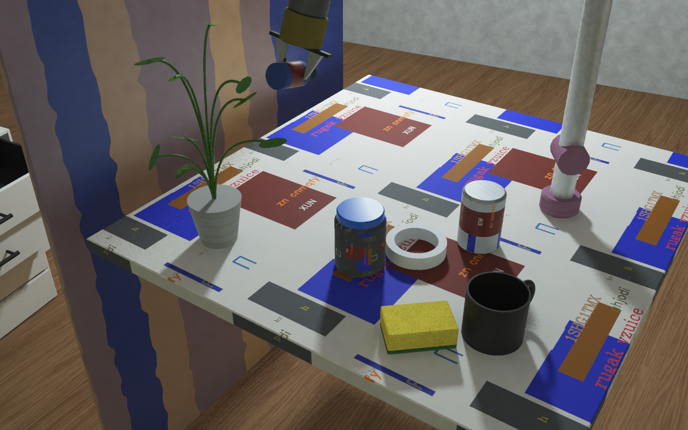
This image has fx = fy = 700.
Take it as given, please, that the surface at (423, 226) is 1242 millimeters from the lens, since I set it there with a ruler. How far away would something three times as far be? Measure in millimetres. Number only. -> 3726
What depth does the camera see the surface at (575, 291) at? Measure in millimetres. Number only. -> 1128
